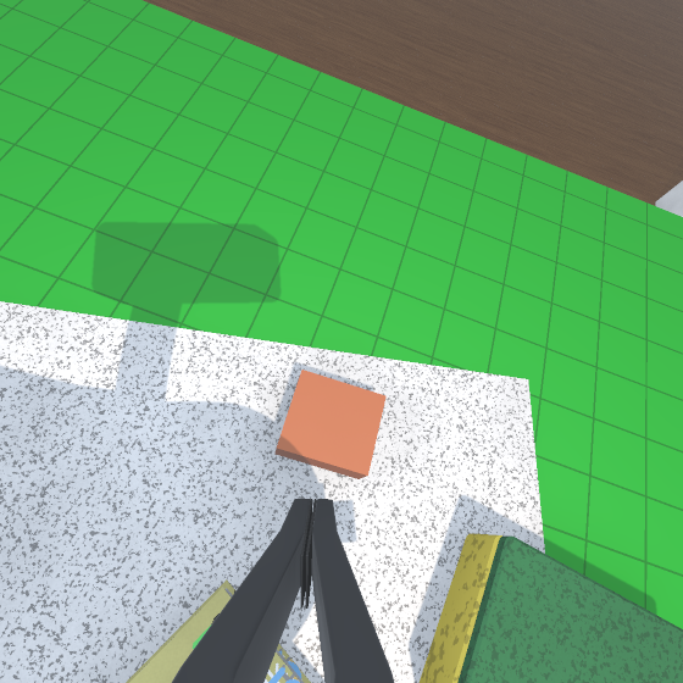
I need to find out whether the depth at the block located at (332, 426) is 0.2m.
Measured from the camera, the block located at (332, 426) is 0.16m away.
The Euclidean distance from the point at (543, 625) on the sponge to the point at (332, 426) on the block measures 0.092m.
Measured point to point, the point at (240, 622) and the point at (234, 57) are 0.283m apart.
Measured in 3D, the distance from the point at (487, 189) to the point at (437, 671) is 0.232m.
